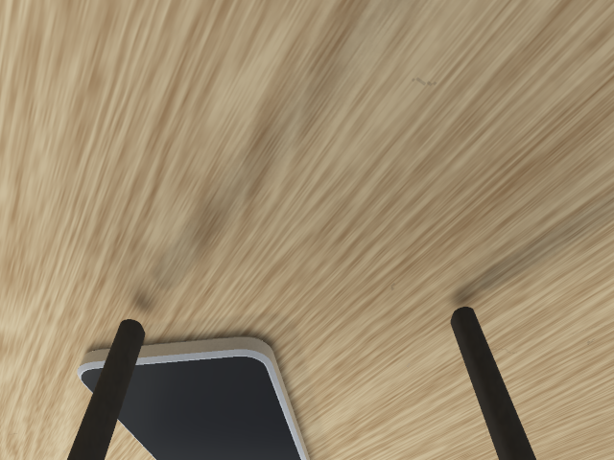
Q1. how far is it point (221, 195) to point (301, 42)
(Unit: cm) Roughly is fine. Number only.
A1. 4

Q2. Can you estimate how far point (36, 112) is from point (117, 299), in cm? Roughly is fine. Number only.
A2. 6

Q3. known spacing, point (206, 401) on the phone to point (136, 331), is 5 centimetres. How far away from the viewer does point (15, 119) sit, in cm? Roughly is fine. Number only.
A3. 9

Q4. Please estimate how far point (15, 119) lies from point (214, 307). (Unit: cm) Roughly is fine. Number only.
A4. 7

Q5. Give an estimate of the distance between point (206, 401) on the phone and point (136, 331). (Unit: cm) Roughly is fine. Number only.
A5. 5

